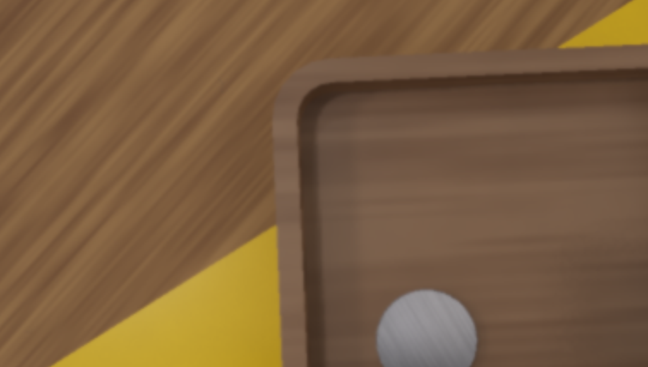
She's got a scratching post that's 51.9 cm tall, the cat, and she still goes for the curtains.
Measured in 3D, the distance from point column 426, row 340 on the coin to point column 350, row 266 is 2.3 cm.
